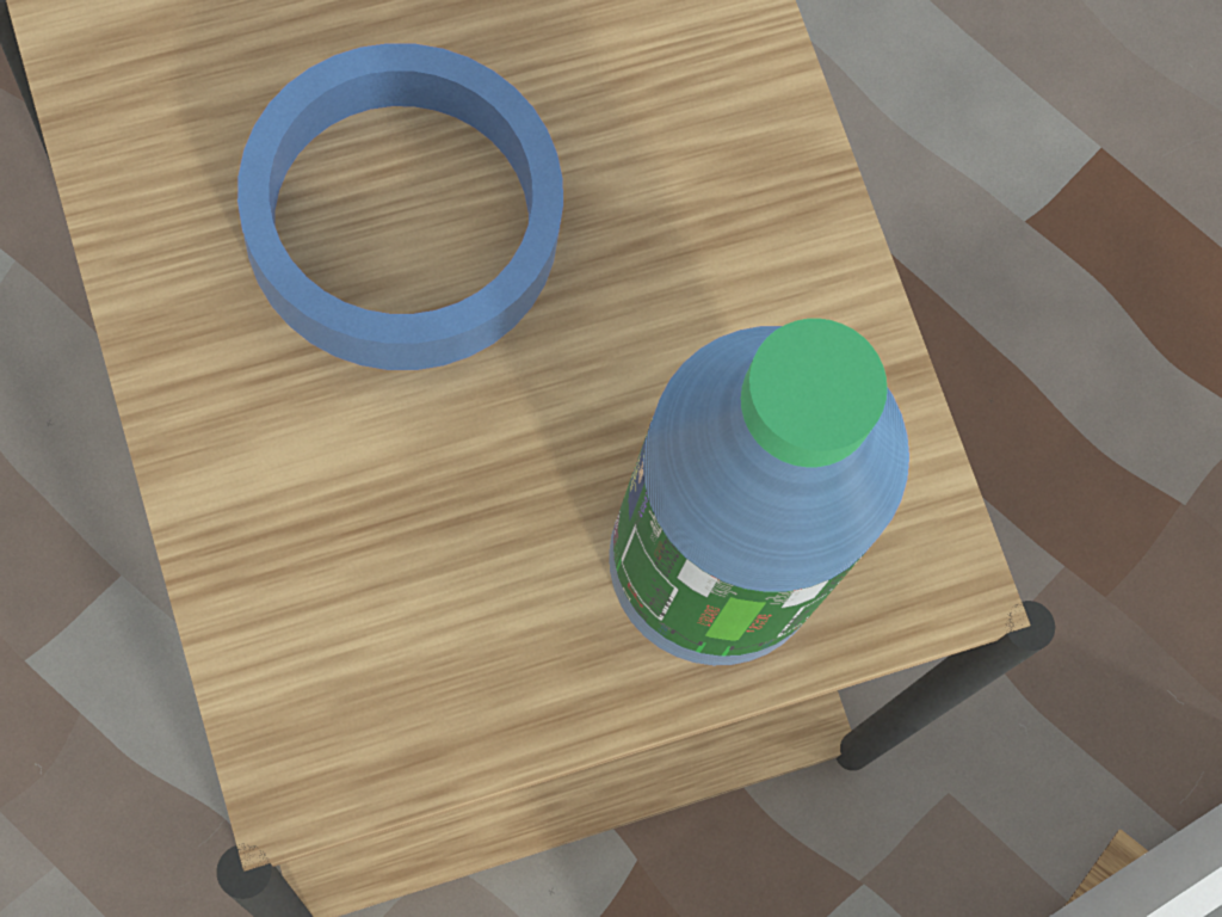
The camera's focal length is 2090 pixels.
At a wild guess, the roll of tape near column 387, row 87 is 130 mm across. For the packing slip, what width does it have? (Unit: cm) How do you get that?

Depth ≈ 60.4 cm
Endpoints: (239, 206), (562, 206)
Apparent span = 562 − 239 = 323 px
True span = depth × apparent span ÷ focal length = 60.4 × 323 ÷ 2090 = 9.3 cm
